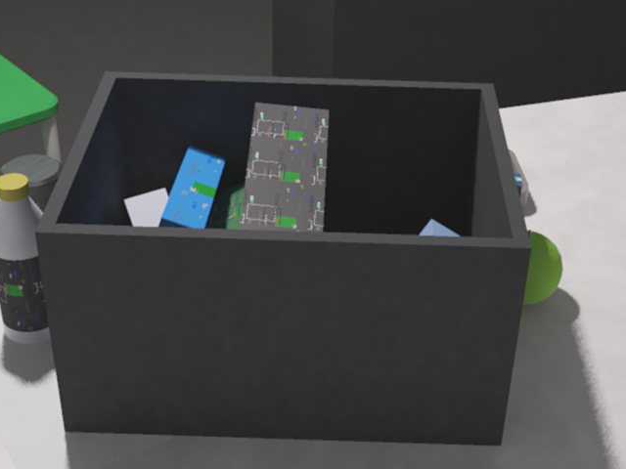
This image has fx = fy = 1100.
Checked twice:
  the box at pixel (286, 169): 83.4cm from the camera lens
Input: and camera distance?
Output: 83.4cm
